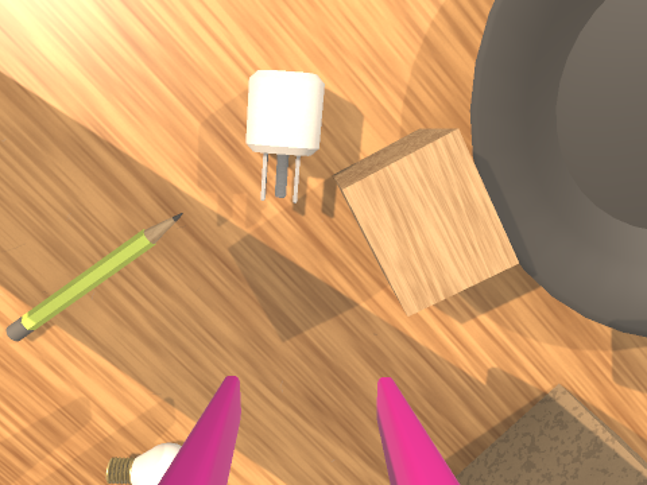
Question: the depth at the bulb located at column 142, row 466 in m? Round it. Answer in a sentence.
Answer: Seen from the camera, the bulb located at column 142, row 466 lies at a depth of 0.22 m.

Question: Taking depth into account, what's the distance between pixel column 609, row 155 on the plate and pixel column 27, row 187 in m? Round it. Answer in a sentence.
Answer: Going straight from pixel column 609, row 155 on the plate to pixel column 27, row 187 covers 0.25 m.

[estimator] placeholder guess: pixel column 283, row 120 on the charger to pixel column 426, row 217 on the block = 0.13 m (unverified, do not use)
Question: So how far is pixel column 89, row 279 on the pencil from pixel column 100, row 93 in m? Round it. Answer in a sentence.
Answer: Measured in 3D, the distance from pixel column 89, row 279 on the pencil to pixel column 100, row 93 is 0.08 m.

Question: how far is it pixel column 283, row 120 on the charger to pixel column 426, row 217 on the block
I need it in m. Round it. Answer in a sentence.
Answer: As the crow flies, pixel column 283, row 120 on the charger to pixel column 426, row 217 on the block is 0.06 m.

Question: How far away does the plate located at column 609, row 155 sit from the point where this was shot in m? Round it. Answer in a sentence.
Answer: The camera is separated from the plate located at column 609, row 155 by 0.21 m.

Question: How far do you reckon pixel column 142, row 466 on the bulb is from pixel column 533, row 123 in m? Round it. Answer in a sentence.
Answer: The 3D distance between pixel column 142, row 466 on the bulb and pixel column 533, row 123 comes to 0.23 m.

